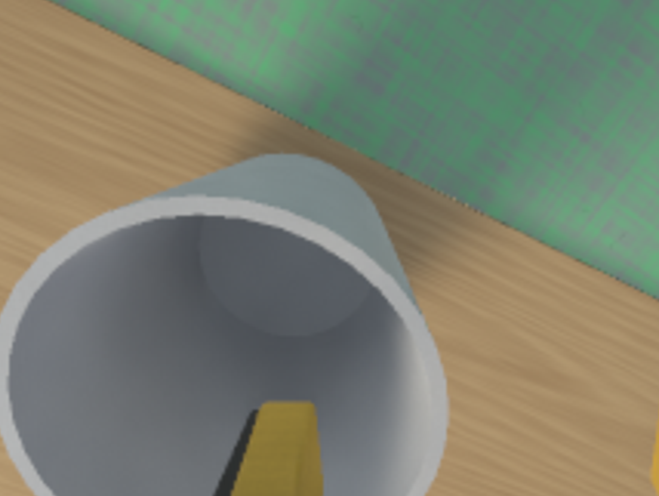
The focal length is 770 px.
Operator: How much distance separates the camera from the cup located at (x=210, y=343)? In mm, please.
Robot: 214 millimetres.
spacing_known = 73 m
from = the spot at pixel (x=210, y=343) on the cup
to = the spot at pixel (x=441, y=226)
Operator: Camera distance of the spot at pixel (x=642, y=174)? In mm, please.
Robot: 214 millimetres.
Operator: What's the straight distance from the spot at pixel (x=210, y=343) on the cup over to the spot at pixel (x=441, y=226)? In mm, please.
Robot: It looks closer to 73 millimetres, so I'd double-check that 73 m.
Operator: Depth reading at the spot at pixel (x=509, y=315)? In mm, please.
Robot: 228 millimetres.
